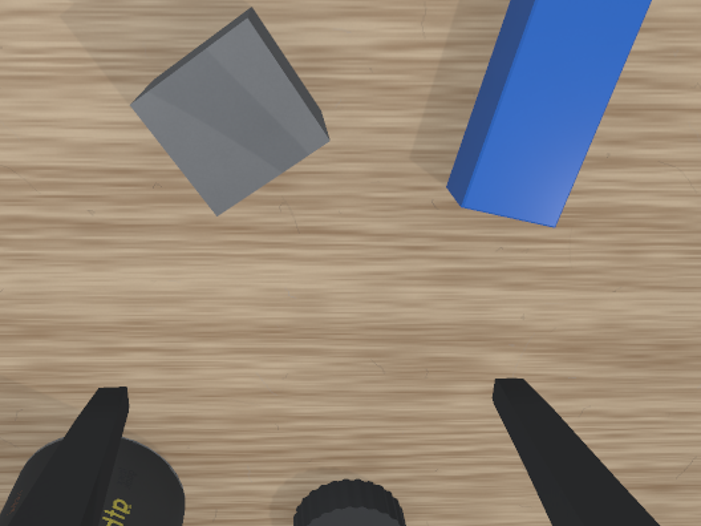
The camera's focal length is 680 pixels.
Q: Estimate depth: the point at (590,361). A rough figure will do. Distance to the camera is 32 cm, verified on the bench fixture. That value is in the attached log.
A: The answer is 32 cm.
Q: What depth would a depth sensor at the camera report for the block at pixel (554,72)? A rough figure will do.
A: That's 24 cm.
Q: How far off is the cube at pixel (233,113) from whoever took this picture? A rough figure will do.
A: 21 cm from the camera.
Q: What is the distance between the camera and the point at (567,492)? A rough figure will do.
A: It's 14 cm away.
